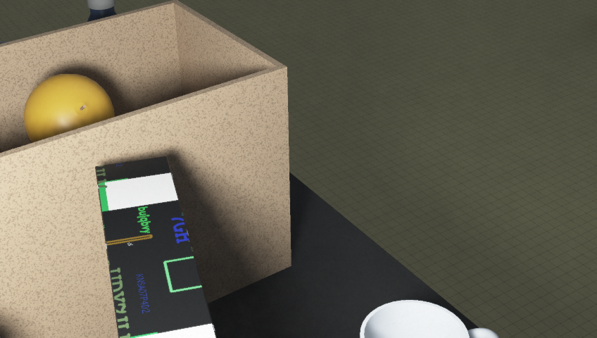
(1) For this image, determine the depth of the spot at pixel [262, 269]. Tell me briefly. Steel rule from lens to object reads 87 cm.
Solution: Based on your figure, 87 cm.
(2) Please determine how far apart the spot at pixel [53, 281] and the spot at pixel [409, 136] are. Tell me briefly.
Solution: Straight line: 184 cm.
